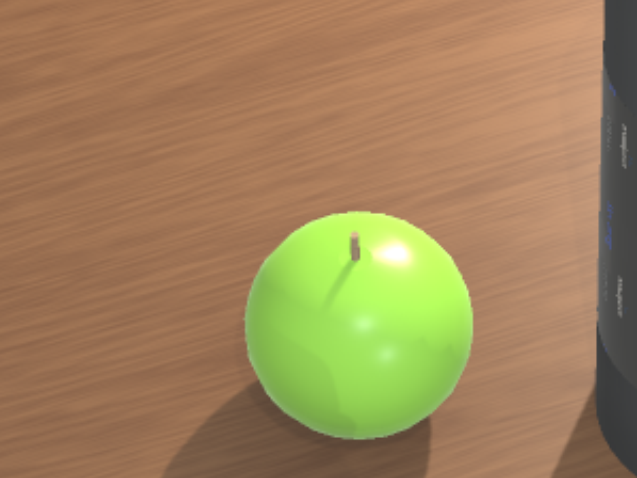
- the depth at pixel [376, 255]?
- About 115.8 cm.
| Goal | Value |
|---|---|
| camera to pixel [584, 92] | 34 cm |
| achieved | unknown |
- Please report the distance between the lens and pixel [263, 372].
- About 116.8 cm.
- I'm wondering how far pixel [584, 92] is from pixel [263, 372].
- About 16.7 cm.
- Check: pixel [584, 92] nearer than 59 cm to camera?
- No.
